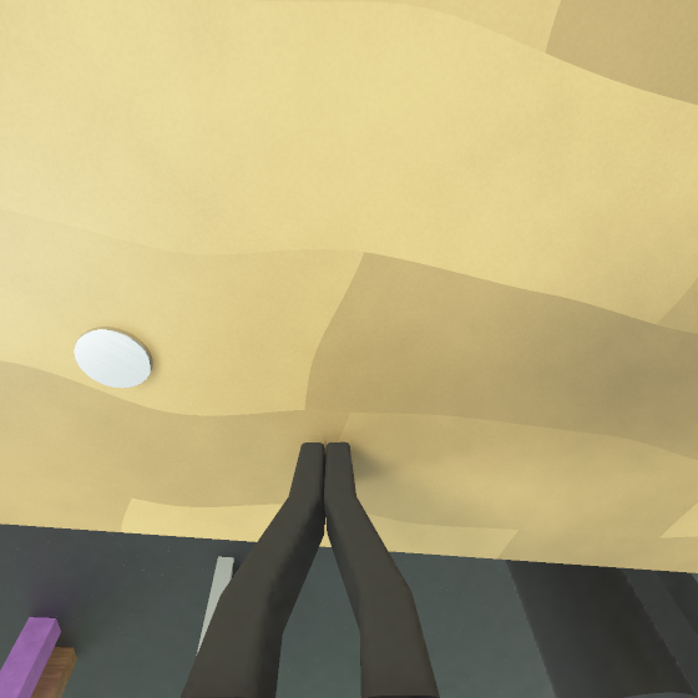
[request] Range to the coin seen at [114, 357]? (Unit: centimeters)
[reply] 11.4 centimeters
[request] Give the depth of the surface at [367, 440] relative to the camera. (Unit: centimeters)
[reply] 14.1 centimeters
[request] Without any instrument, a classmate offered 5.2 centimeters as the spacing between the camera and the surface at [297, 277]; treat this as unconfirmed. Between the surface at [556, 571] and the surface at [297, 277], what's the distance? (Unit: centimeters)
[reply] 35.1 centimeters
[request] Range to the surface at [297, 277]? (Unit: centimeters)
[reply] 10.6 centimeters
